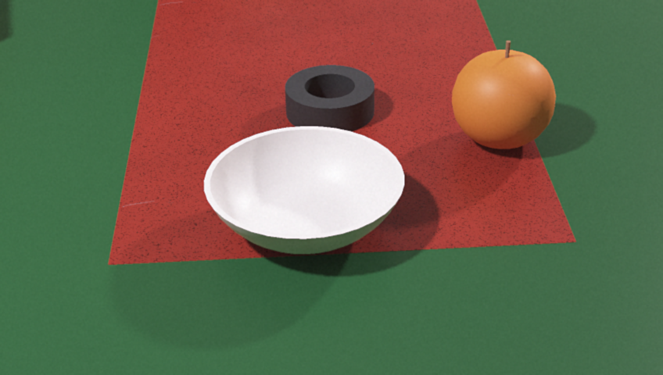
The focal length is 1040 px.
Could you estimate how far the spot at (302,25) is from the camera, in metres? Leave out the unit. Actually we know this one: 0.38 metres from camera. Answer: 0.38
